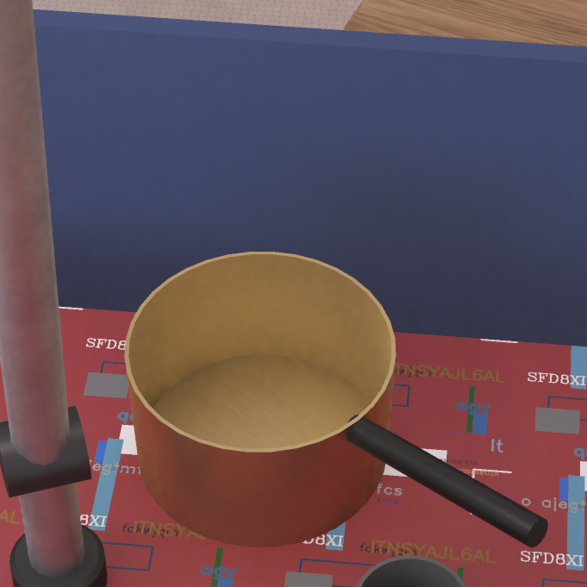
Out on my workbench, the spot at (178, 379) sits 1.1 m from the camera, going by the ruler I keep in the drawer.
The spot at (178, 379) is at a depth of 1.1 m.
